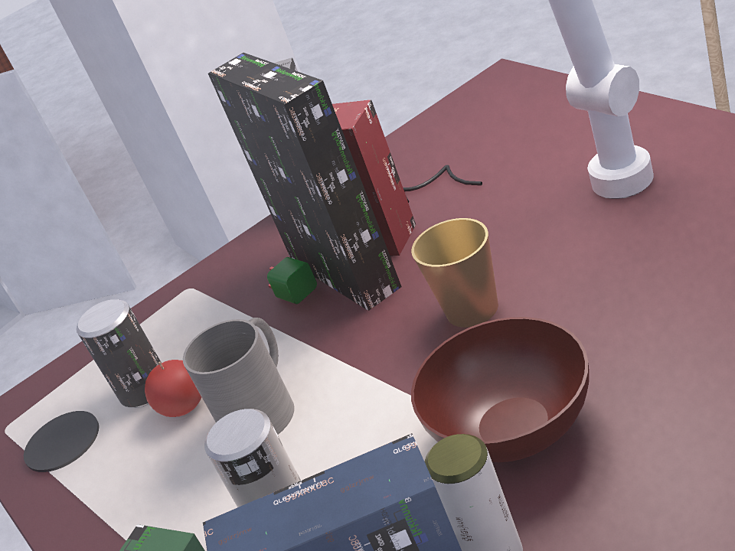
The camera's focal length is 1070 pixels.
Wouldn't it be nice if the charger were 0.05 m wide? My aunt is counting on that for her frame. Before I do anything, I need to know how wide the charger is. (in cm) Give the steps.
Depth ≈ 134.9 cm
Opposite edges: (274, 293), (309, 266)
Span in the image = √((309 − 274)² + (293 − 266)²) = 44 px
Actual span = depth × span in the image / focal length = 134.9 × 44 / 1070 = 5.5 cm
